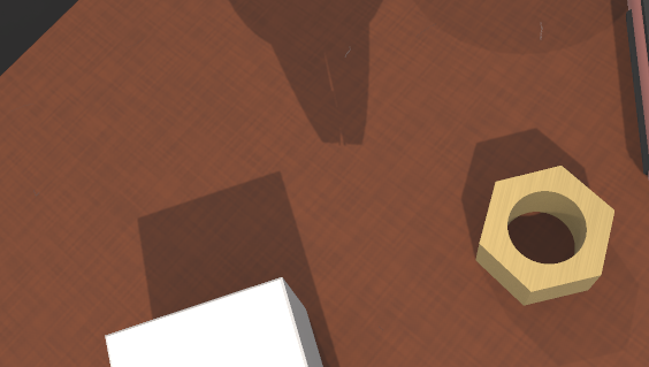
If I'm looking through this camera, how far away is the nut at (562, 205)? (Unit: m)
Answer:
0.248 m.
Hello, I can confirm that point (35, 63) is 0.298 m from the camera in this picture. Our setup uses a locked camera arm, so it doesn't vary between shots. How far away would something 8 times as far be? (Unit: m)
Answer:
That comes to 2.384 m.
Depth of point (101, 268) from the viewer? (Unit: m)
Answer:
The depth is 0.262 m.
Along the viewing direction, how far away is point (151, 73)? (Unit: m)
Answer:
0.289 m from the camera.
